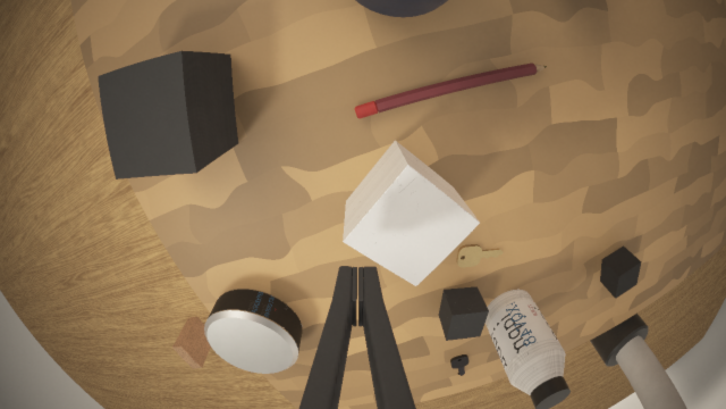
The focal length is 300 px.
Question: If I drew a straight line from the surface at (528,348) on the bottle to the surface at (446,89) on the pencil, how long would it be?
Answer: 19.5 centimeters

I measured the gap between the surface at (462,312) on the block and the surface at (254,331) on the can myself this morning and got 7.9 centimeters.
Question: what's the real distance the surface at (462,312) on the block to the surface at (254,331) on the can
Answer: 7.9 centimeters

